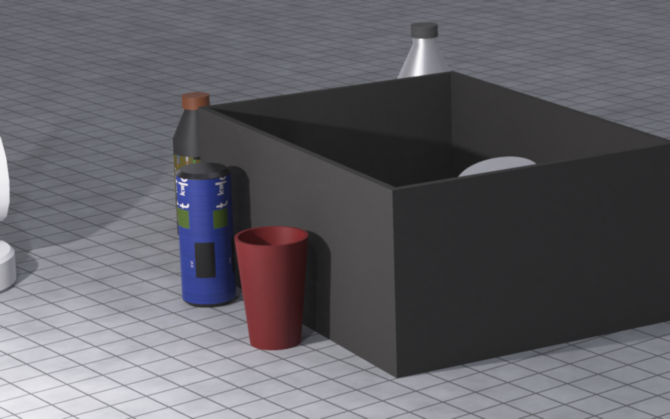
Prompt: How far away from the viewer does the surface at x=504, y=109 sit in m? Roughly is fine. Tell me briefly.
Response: Estimated at 2.3 meters.

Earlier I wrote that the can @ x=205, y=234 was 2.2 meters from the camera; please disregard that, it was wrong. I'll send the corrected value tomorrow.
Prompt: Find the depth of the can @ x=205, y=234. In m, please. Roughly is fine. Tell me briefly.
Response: 2.1 meters, roughly.

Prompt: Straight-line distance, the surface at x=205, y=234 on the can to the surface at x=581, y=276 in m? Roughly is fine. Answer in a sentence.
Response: It's about 0.4 meters.

